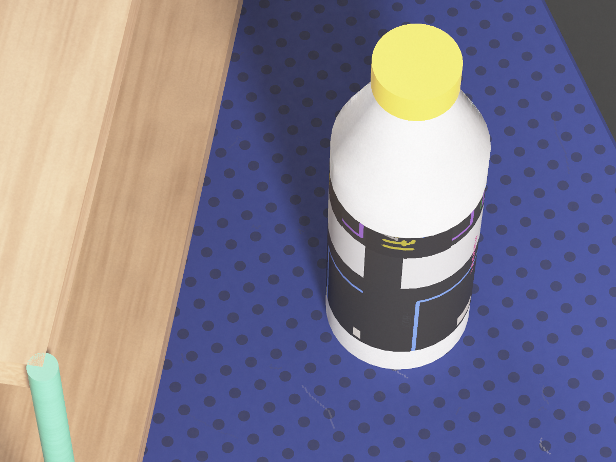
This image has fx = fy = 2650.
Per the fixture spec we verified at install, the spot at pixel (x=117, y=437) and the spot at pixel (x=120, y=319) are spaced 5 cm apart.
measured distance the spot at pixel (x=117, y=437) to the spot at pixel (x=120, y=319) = 5 cm
